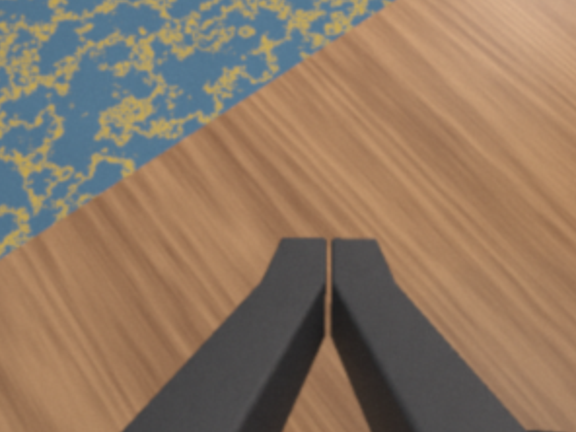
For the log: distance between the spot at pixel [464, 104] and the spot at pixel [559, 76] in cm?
6
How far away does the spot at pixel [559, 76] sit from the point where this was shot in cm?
33
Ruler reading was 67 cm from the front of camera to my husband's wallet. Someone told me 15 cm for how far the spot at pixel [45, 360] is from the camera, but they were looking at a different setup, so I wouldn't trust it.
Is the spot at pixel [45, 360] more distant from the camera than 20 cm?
Yes
